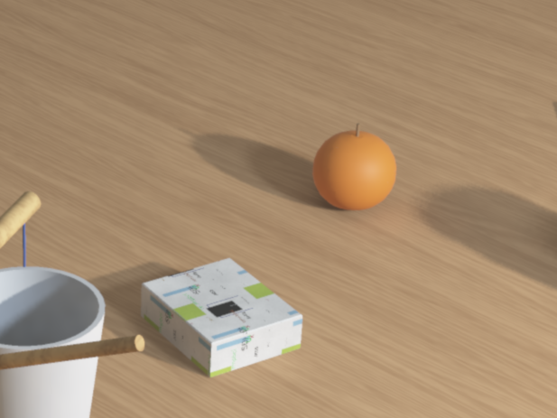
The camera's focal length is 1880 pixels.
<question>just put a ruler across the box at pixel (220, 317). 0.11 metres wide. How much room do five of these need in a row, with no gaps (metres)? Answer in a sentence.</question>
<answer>That comes to 0.55 metres.</answer>
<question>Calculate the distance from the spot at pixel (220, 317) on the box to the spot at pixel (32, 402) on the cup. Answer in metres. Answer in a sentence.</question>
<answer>The 3D distance between the spot at pixel (220, 317) on the box and the spot at pixel (32, 402) on the cup comes to 0.42 metres.</answer>
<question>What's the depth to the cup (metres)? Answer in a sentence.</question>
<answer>The camera depth at the cup is 1.242 metres.</answer>
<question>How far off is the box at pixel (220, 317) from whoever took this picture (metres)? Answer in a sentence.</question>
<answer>The camera is separated from the box at pixel (220, 317) by 1.634 metres.</answer>
